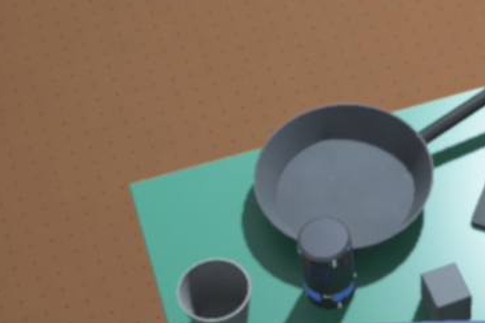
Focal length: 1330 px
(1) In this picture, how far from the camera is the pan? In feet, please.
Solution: approx. 6 ft
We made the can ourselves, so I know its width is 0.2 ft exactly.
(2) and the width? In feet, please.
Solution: 0.2 ft
